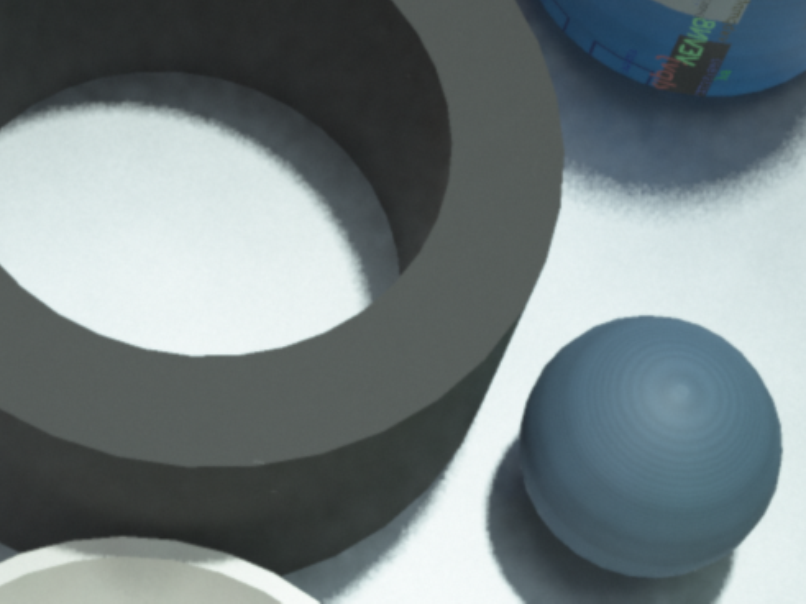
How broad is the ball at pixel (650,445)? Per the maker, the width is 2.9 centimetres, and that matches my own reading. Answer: Width-wise, the ball at pixel (650,445) comes in at 2.9 centimetres.
